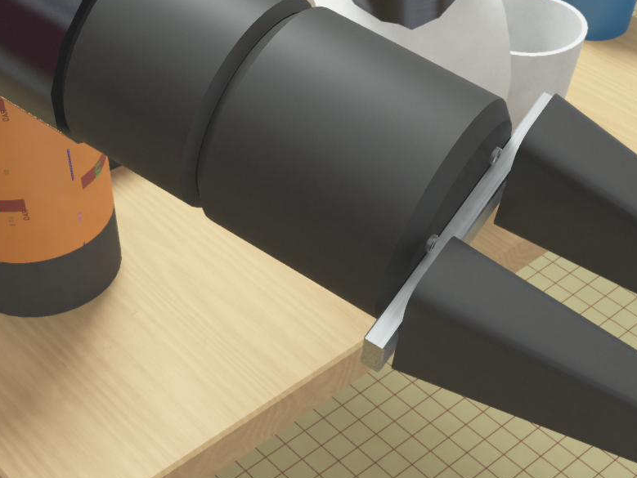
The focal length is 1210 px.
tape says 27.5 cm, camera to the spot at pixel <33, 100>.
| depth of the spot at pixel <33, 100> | 27.5 cm |
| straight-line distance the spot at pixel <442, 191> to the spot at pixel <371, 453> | 101.5 cm |
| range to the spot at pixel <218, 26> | 25.4 cm |
